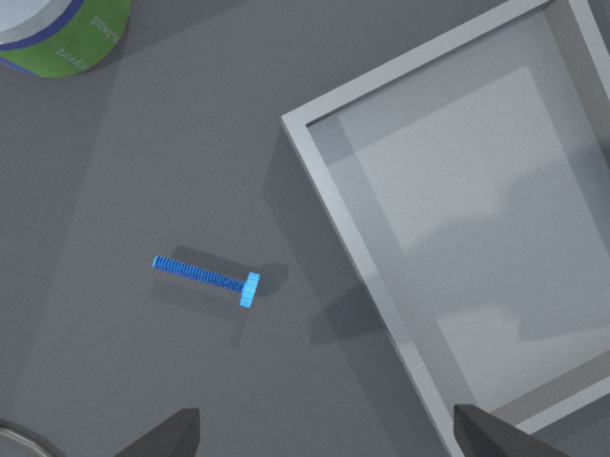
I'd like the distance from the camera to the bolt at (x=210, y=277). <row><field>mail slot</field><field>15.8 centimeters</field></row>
Maybe 16.6 centimeters.
